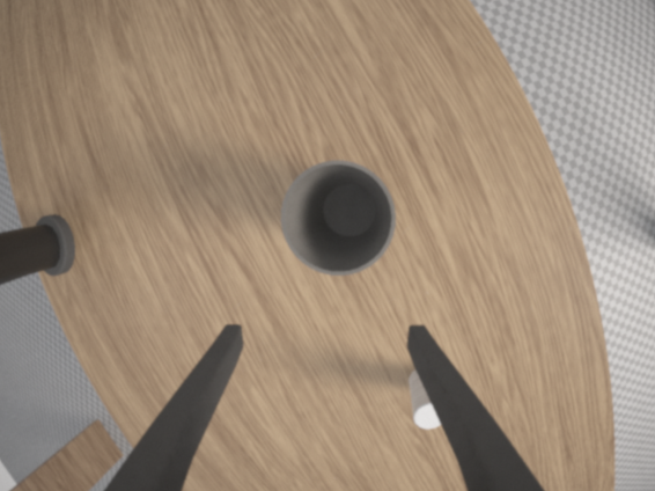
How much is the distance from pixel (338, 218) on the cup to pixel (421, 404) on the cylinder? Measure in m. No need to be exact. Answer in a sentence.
Pixel (338, 218) on the cup and pixel (421, 404) on the cylinder are 0.2 meters apart.

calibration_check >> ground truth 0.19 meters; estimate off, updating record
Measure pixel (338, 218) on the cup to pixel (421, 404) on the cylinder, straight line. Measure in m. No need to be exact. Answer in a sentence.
Measured point to point, pixel (338, 218) on the cup and pixel (421, 404) on the cylinder are 0.19 meters apart.

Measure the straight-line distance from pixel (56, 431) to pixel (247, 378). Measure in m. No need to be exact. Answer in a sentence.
In the real scene, pixel (56, 431) and pixel (247, 378) are separated by 2.42 meters, point to point.

